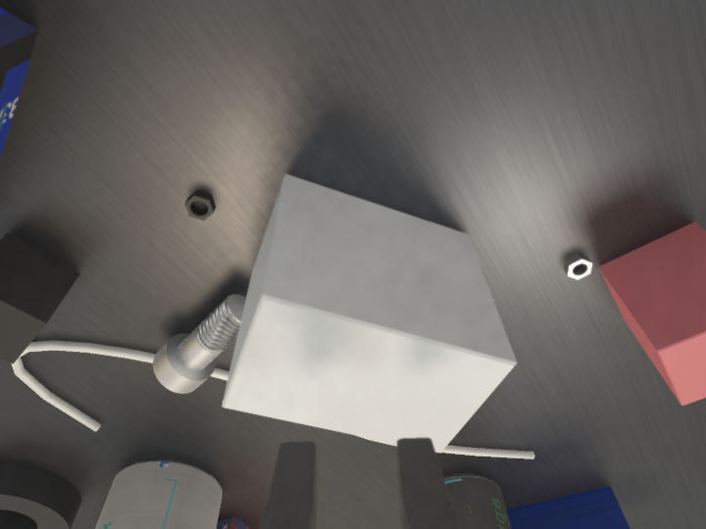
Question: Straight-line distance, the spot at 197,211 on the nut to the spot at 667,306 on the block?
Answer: 182 millimeters

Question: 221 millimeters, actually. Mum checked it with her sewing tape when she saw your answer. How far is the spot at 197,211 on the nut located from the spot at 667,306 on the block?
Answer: 221 millimeters

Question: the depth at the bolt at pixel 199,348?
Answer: 259 millimeters

